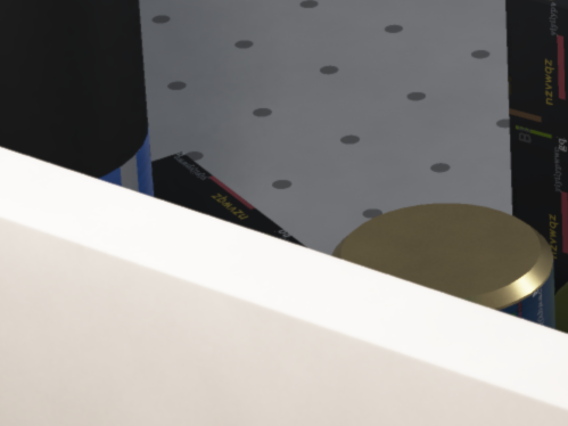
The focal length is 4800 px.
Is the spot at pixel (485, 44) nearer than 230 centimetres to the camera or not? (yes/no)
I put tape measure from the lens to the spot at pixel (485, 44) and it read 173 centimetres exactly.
Yes

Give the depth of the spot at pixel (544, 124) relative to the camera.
151 centimetres

